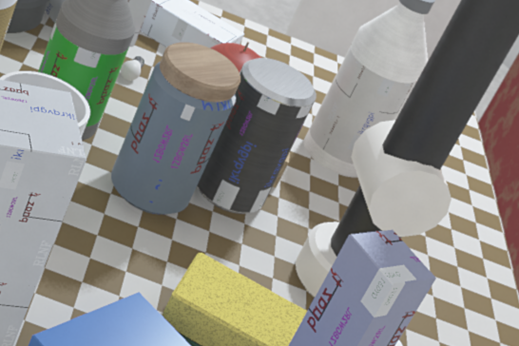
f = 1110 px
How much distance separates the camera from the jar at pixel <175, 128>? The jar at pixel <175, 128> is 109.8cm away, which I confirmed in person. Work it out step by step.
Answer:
Distance from the camera ≈ 109.8 cm (from the question)
No estimate is needed, so the answer is 109.8 cm.
